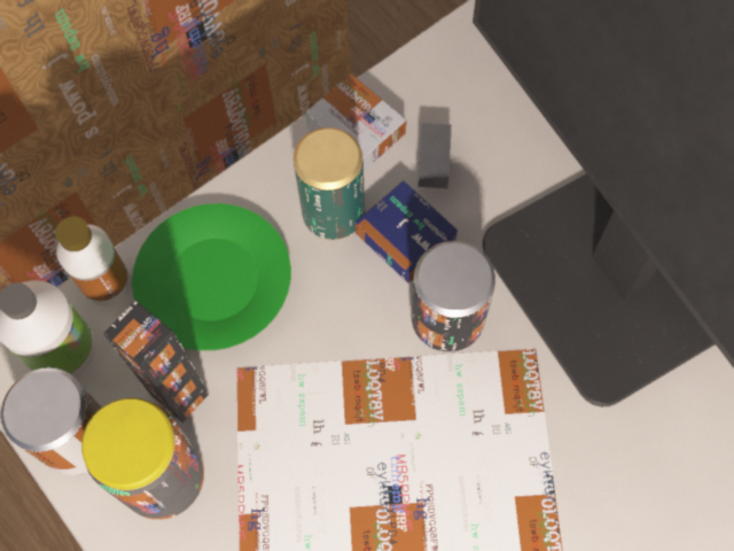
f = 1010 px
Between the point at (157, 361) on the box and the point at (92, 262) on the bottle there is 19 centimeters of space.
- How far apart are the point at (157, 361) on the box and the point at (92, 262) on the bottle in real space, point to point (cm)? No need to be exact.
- 19 centimeters.
